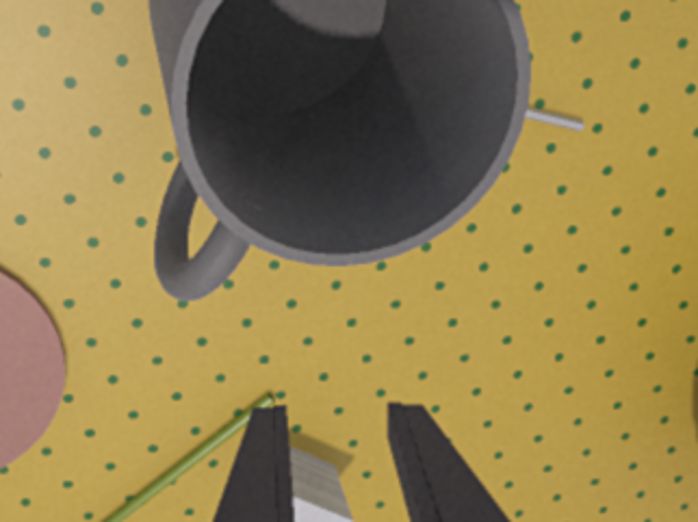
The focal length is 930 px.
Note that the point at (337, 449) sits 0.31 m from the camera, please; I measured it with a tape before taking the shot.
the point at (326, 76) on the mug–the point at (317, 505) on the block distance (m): 0.129
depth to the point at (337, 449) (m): 0.31
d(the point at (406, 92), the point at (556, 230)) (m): 0.094
